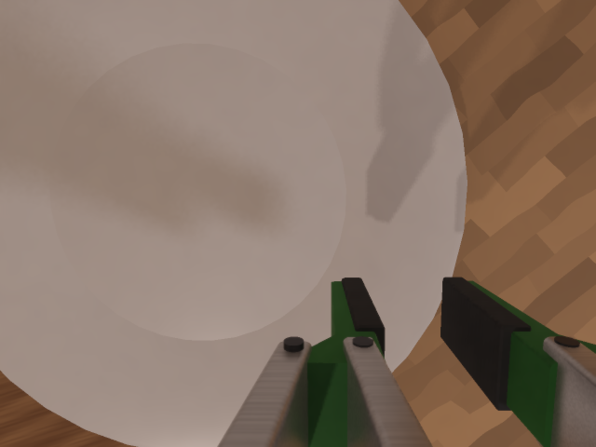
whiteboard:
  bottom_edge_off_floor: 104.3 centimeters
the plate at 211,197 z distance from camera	19.1 centimeters
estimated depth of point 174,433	19.4 centimeters
